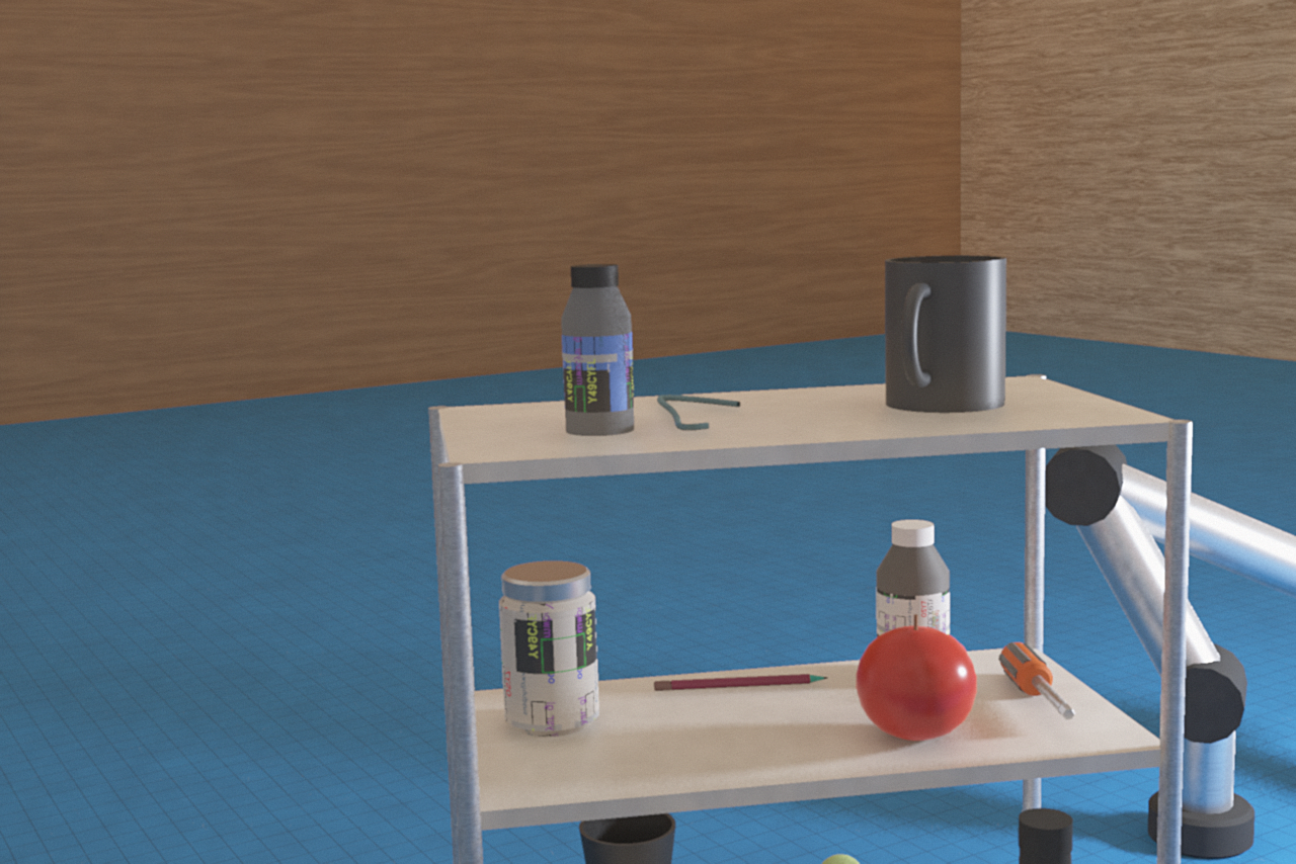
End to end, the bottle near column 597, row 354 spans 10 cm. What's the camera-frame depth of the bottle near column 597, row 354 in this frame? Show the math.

Real span: about 10.0 cm (your figure)
Opposite edges: (594, 264), (600, 435)
Apparent span = sqrt((600 - 594)^2 + (435 - 264)^2) = 171 px
Focal length: about 1590 px
Distance = focal length * real span / apparent span = 1590 * 10.0 / 171 = 93.0 cm
